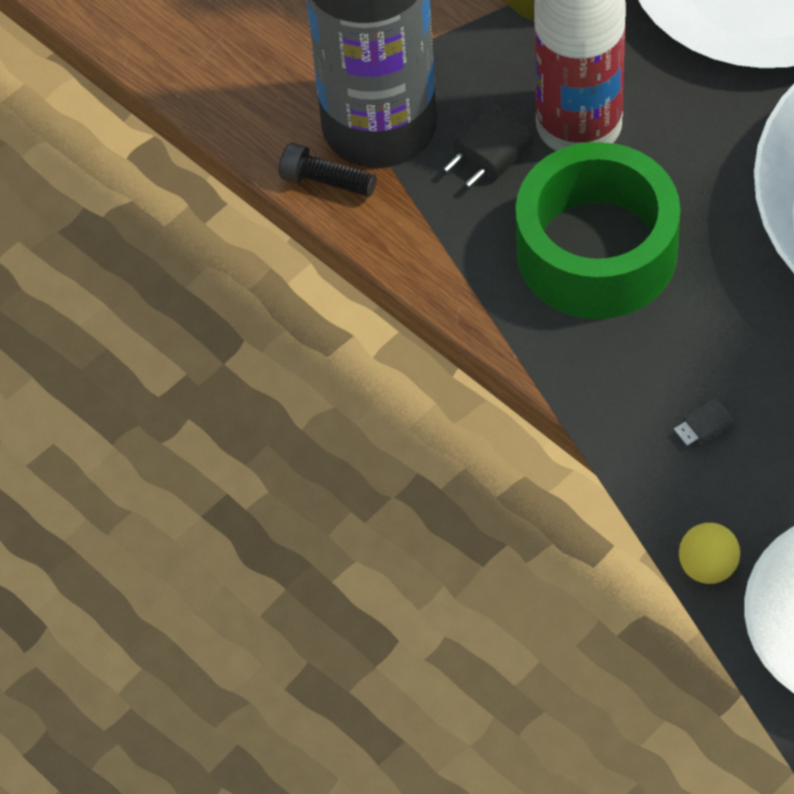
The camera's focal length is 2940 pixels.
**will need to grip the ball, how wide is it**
4 cm

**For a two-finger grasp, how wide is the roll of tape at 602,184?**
10 cm

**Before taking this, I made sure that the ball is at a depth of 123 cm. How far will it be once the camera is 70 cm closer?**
53 cm

